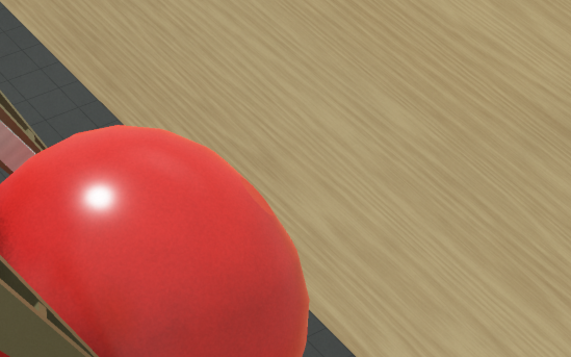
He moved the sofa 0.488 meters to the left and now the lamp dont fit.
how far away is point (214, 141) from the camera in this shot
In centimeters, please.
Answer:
213.5
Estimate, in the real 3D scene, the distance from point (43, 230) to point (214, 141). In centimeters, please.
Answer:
181.4
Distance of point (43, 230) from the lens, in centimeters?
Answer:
32.2
